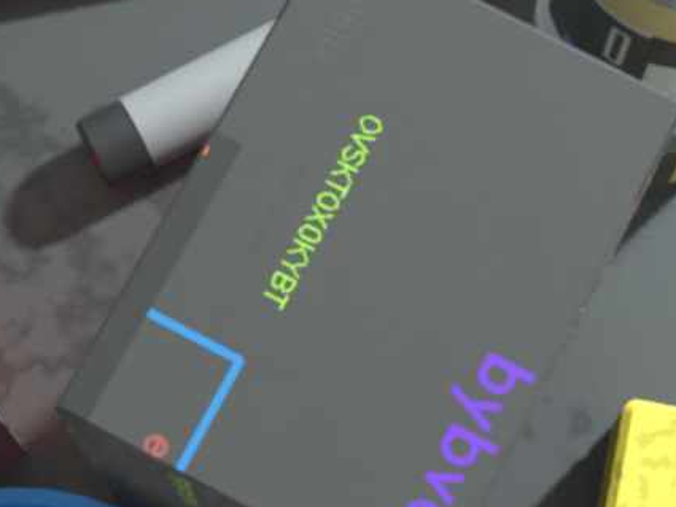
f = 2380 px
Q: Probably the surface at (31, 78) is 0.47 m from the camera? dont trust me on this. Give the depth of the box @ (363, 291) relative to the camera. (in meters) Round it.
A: 0.39
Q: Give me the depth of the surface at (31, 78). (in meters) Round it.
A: 0.57
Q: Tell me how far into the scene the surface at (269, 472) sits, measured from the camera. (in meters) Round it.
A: 0.38
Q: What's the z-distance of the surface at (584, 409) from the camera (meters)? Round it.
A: 0.55
